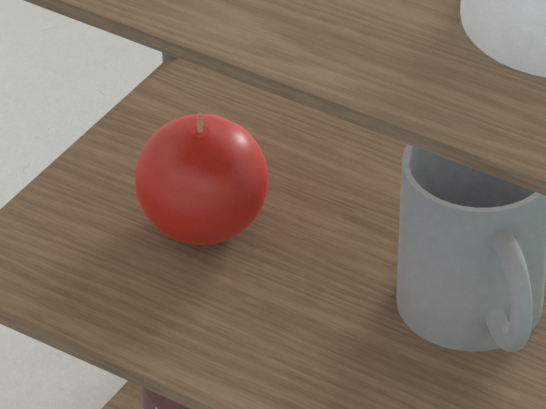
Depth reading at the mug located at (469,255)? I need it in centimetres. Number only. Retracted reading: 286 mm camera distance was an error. 108.2
